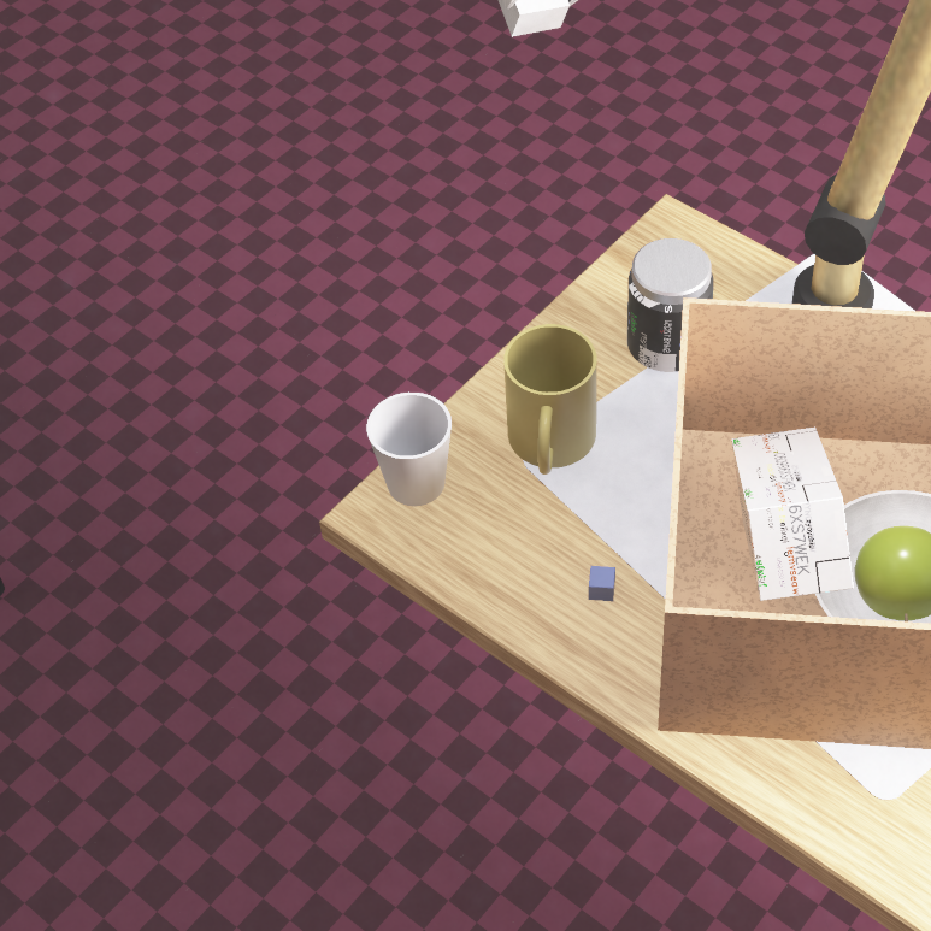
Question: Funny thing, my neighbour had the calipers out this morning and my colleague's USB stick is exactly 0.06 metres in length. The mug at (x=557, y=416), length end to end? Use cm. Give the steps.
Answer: Depth ≈ 151.5 cm
Endpoints: (549, 324), (549, 471)
Size in the image = 471 − 324 = 147 px
Focal length ≈ 1790 px
Physical size = depth × size in the image ÷ focal length = 151.5 × 147 ÷ 1790 = 12.4 cm
